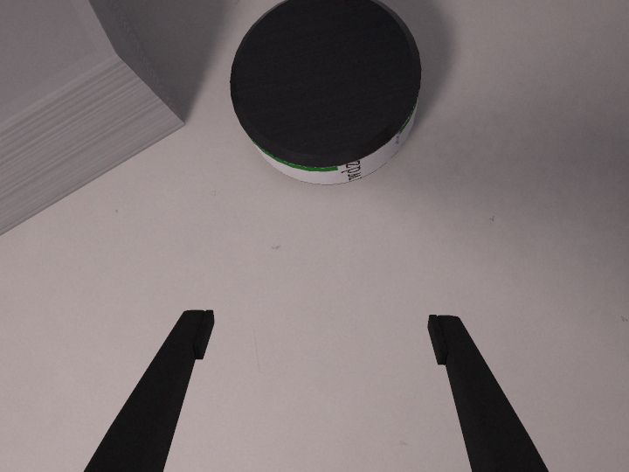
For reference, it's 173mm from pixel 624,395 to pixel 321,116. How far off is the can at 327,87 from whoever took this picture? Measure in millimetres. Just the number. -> 208
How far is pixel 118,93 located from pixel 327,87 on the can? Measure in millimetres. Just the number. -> 89
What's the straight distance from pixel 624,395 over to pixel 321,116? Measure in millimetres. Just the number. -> 173
